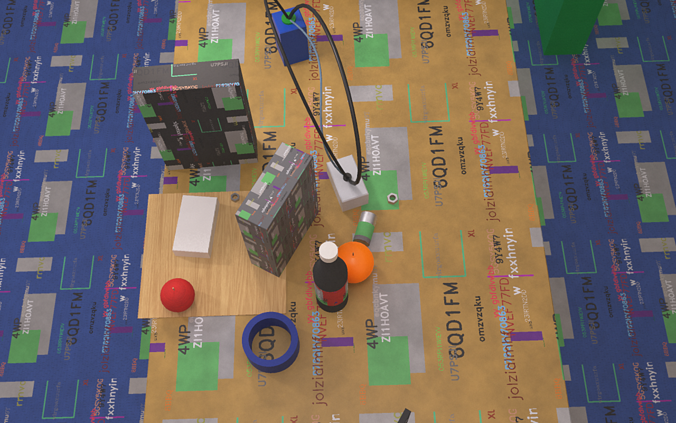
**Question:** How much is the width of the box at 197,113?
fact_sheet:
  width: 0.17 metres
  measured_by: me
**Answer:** 0.17 metres

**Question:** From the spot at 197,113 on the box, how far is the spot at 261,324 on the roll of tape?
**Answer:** approx. 0.36 metres

